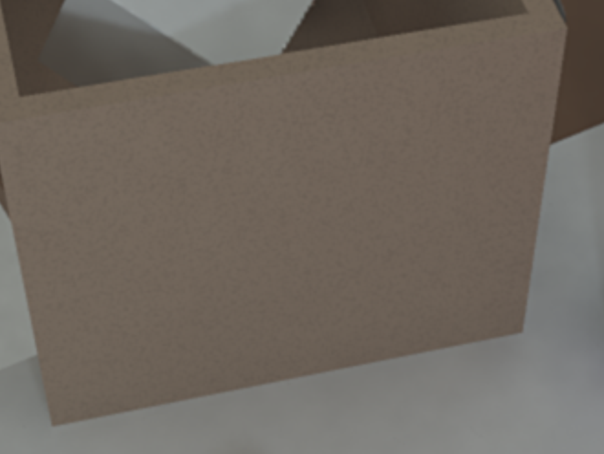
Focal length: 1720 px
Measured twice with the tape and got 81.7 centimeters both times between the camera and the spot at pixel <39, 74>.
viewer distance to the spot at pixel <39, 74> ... 81.7 centimeters
